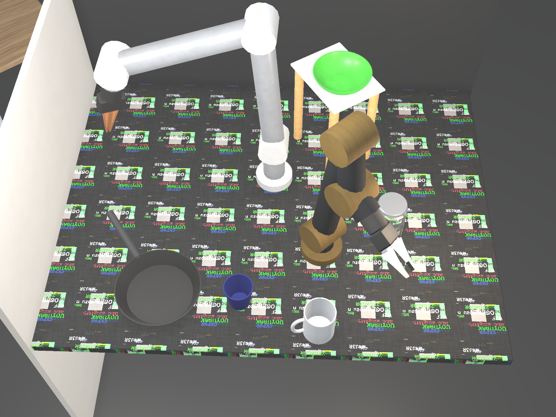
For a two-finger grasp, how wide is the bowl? 0.5 feet
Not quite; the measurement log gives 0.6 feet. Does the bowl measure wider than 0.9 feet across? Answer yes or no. no
